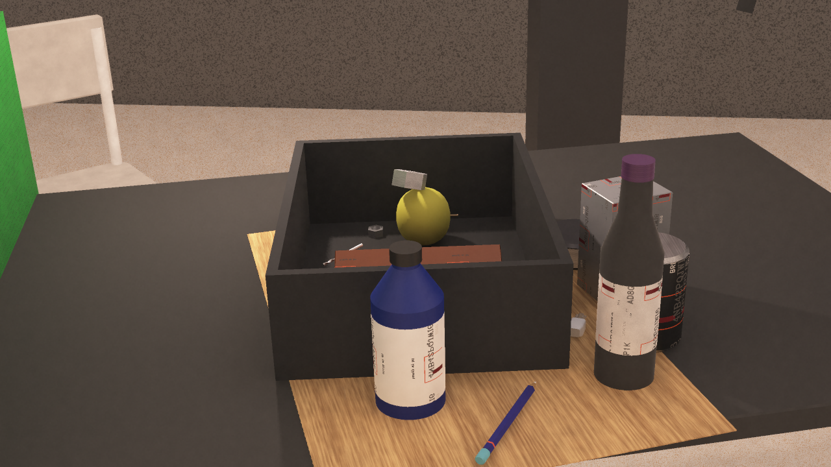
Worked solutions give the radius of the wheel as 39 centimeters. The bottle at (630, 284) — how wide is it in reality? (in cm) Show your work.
Depth ≈ 94.9 cm
Opposite edges: (599, 269), (662, 274)
Apparent size = √((662 - 599)² + (274 - 269)²) = 63 px
Focal length ≈ 1000 px
True size = depth × apparent size / focal length = 94.9 × 63 / 1000 = 6.0 cm
